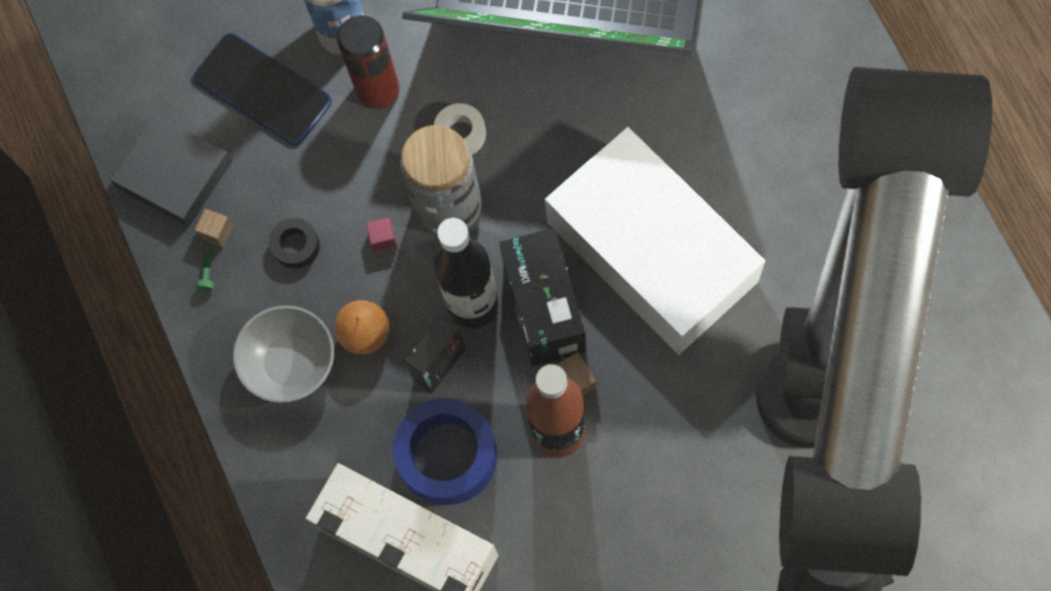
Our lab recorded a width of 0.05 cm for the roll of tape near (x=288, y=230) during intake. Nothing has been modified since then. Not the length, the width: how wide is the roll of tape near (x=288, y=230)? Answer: I think there's been a mix-up: it looks like 0.05 metres, not 0.05 cm.
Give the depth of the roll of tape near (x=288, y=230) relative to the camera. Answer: about 1.66 metres
